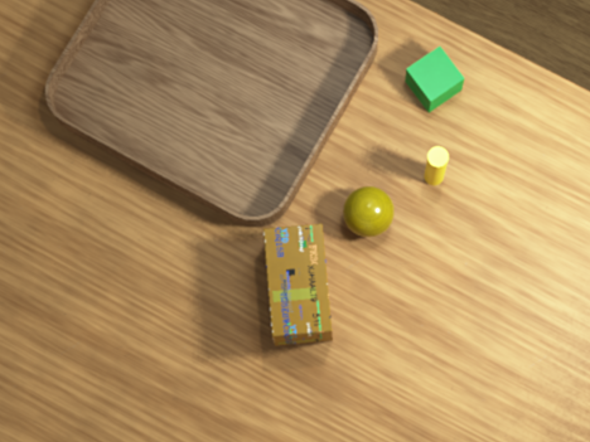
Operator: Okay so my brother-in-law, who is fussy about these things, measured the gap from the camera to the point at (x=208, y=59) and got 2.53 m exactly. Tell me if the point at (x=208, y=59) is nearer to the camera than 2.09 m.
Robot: no
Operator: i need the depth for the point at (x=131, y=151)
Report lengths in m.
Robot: 2.5 m
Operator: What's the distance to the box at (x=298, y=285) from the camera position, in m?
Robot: 2.35 m
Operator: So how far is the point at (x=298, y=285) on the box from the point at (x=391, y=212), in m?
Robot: 0.19 m
